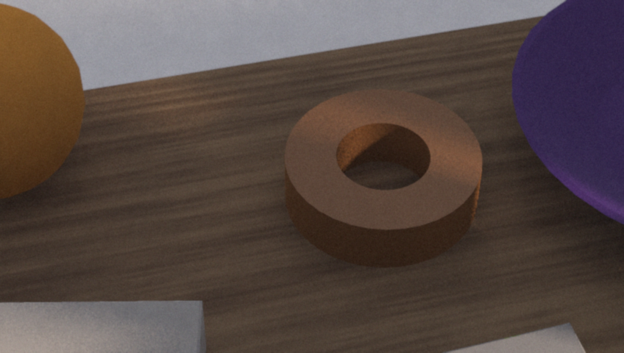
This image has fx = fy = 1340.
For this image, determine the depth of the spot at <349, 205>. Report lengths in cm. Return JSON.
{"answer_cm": 43.6}
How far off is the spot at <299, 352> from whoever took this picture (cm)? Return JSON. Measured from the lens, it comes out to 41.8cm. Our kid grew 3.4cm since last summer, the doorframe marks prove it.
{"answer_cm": 41.8}
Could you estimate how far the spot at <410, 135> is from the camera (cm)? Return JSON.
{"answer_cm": 46.2}
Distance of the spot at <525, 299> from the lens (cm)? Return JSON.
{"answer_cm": 43.3}
